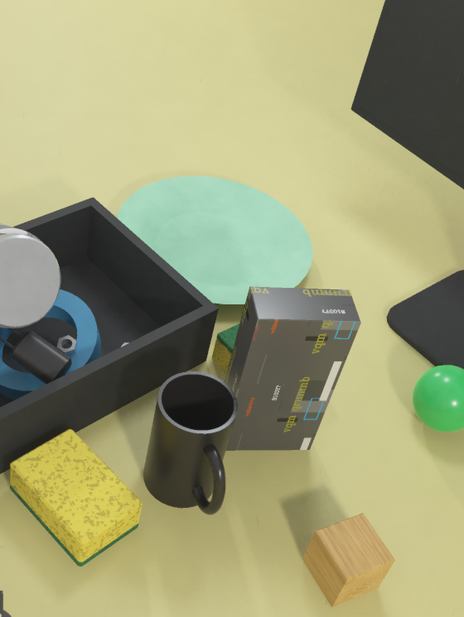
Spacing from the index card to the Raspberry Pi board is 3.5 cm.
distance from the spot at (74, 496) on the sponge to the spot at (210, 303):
23.6 cm.
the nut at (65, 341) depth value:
80.1 cm.
